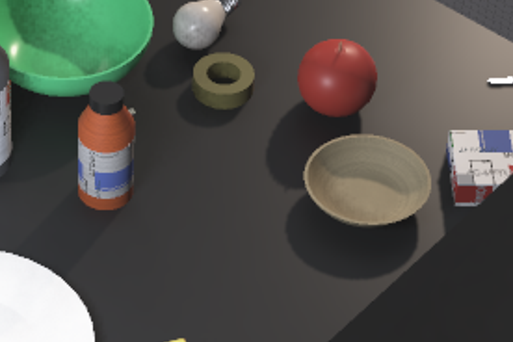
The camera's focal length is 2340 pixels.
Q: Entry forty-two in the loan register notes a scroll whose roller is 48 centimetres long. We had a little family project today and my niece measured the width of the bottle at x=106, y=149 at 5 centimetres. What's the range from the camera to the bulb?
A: ~235 centimetres.
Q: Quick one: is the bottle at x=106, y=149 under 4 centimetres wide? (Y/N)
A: N.
